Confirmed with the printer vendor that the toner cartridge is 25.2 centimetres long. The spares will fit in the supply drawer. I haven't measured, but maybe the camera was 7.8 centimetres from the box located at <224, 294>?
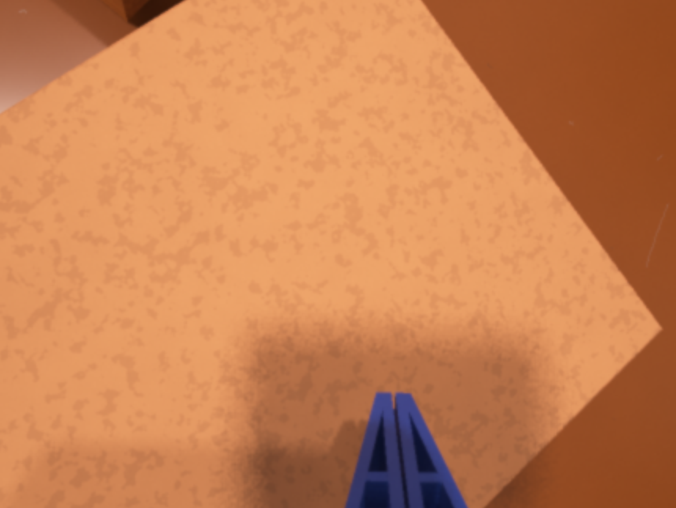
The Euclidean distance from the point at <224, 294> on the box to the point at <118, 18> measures 8.9 centimetres.
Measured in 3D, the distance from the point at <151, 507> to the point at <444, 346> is 8.1 centimetres.
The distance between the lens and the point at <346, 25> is 17.3 centimetres.
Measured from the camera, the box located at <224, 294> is 16.1 centimetres away.
